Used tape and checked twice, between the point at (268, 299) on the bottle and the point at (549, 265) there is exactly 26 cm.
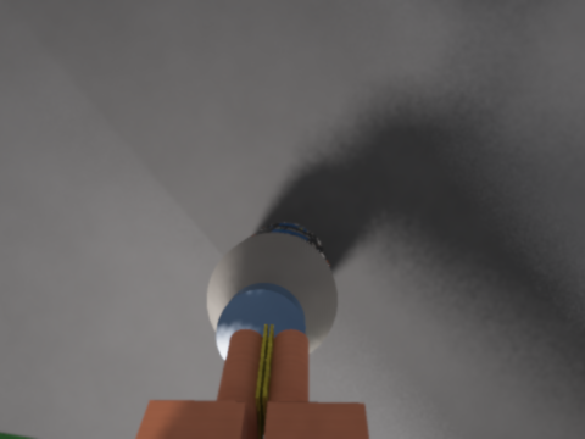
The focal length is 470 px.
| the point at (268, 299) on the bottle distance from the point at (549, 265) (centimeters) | 26 |
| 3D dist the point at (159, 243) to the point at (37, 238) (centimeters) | 9 |
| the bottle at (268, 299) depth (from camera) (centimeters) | 16 |
